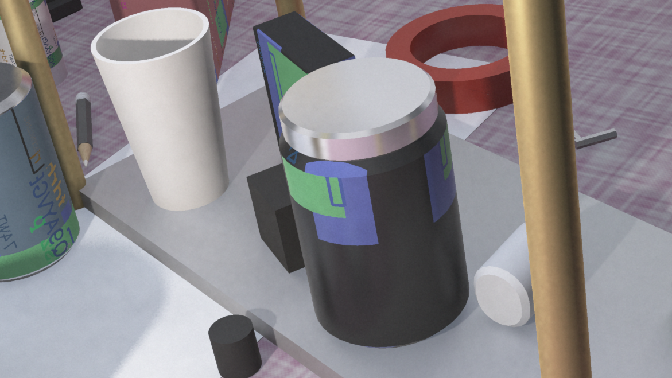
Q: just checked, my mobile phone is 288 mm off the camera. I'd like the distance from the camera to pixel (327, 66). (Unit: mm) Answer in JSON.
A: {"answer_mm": 620}
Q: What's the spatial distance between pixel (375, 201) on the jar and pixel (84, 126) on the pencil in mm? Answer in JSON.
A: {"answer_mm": 359}
